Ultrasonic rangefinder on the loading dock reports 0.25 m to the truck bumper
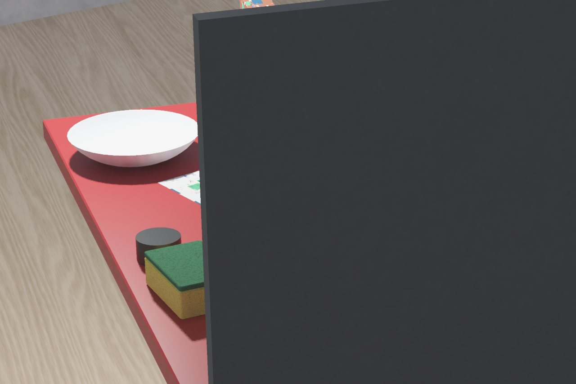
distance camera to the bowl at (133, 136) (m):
2.48
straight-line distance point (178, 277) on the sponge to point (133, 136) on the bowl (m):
0.55
